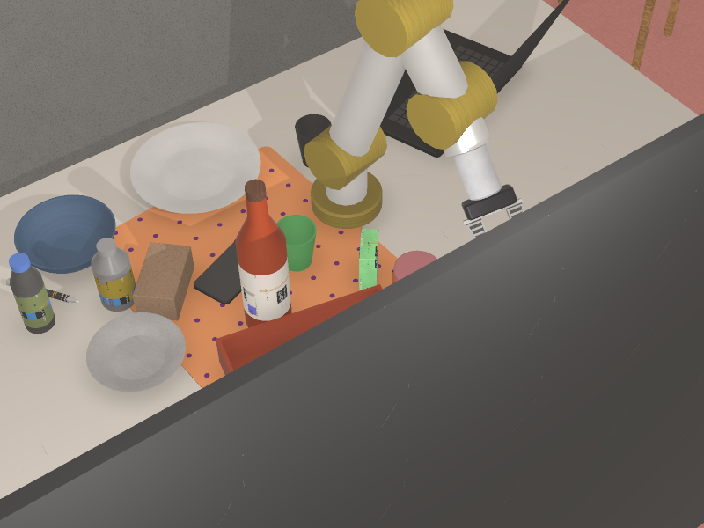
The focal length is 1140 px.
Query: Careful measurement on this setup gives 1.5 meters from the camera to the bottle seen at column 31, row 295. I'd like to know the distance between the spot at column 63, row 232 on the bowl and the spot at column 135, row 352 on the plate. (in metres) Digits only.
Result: 0.26
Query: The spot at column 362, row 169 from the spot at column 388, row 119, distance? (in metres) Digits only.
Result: 0.24
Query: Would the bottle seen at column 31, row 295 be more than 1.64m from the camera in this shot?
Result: No.
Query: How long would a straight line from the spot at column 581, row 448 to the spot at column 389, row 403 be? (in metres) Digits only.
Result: 0.51
